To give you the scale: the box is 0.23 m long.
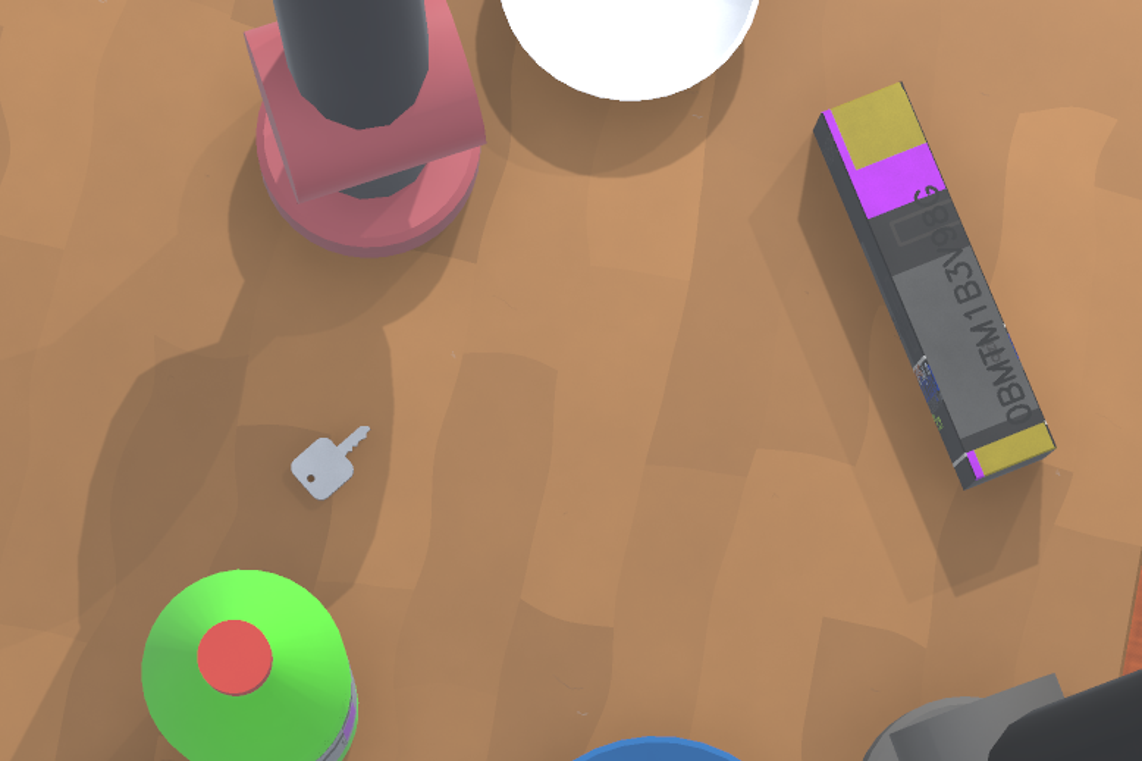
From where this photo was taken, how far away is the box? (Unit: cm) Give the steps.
Real size ≈ 23.0 cm (given)
Edge pixels: (855, 99), (1011, 471)
Apparent size = sqrt((1011 - 855)^2 + (471 - 99)^2) = 403 px
Focal length ≈ 3530 px
Depth = focal length * real size / apparent size = 3530 * 23.0 / 403 = 201.5 cm
